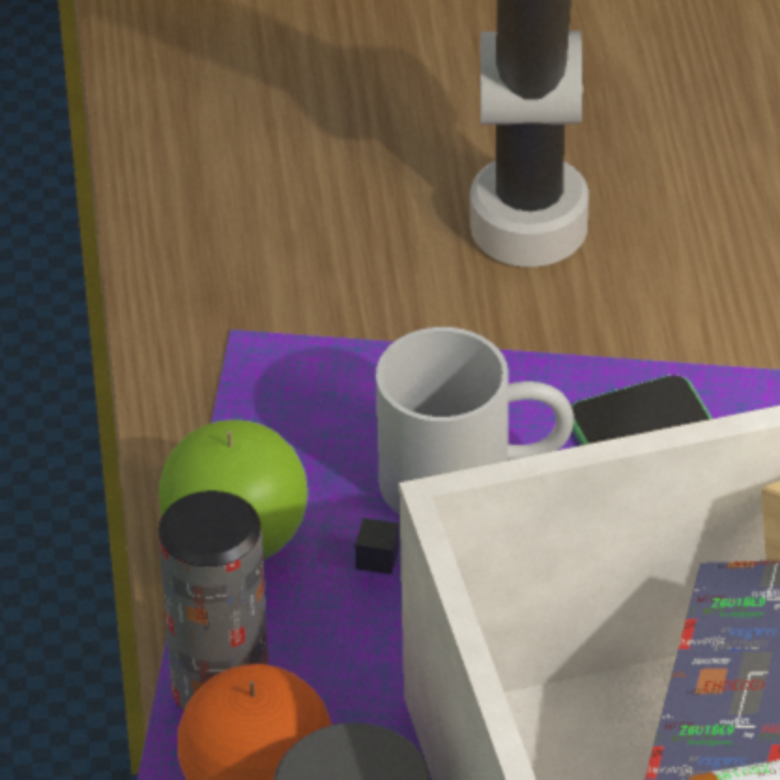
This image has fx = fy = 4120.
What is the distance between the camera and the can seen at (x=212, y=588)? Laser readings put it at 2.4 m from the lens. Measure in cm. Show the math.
Distance = 240.0 cm (given)
Answer: 240.0 cm
